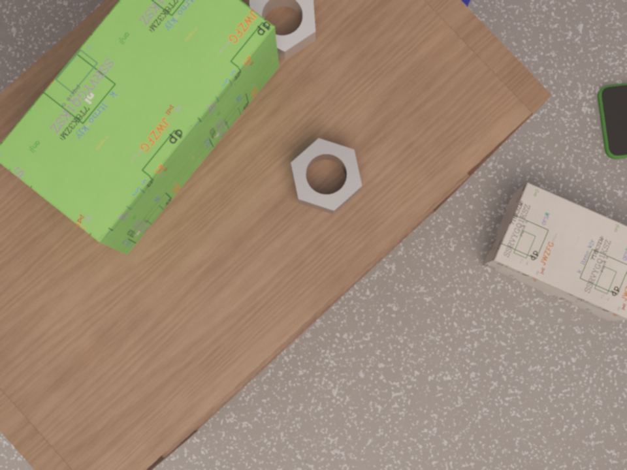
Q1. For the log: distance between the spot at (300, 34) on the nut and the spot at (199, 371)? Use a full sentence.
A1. The spot at (300, 34) on the nut and the spot at (199, 371) are 0.176 m apart.

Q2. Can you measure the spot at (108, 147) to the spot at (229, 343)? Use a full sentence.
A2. Between the spot at (108, 147) and the spot at (229, 343), the distance is 0.123 m.

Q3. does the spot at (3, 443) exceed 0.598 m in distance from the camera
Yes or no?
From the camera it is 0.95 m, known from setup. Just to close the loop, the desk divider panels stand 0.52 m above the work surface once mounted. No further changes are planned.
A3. Yes

